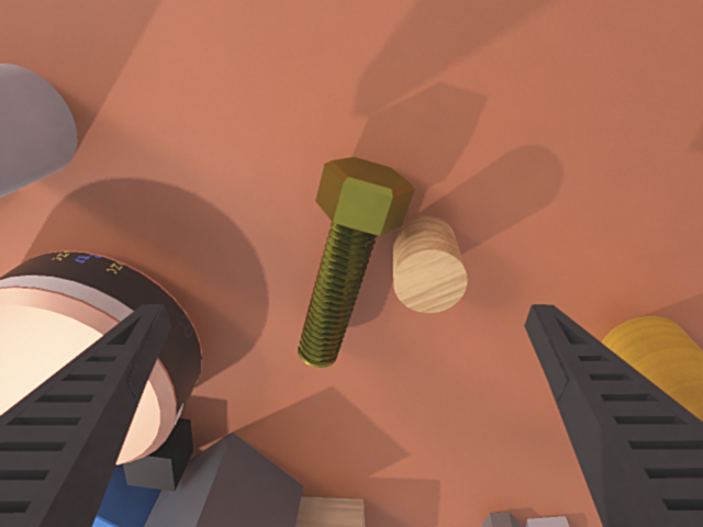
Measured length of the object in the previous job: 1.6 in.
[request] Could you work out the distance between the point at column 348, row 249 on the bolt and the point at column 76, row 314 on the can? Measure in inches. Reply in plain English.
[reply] roughly 3.5 in
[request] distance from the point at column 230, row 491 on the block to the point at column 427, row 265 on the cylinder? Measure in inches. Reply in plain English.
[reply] I'd say 5.4 in.
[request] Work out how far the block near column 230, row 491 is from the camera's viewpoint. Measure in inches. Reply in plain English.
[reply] Maybe 7.7 in.
